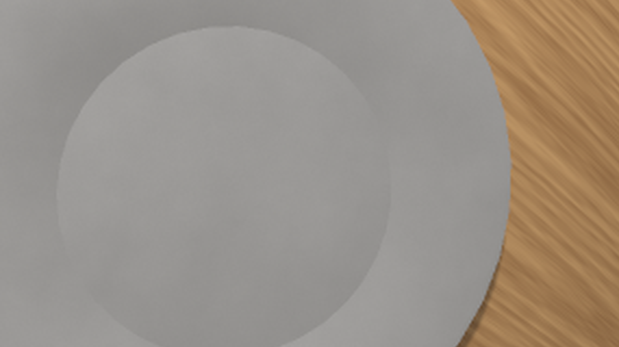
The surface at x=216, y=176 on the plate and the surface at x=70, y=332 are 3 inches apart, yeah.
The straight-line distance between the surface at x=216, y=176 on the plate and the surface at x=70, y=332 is 3 inches.
